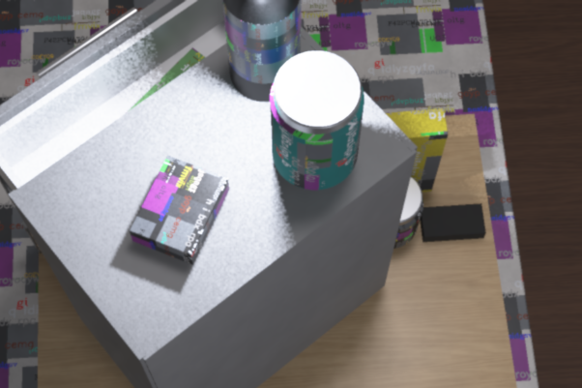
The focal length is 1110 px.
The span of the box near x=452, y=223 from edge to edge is 50 mm.
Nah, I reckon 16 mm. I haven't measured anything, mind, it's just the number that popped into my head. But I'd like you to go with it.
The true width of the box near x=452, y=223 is 50 mm.
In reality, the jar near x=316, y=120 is 85 mm wide.
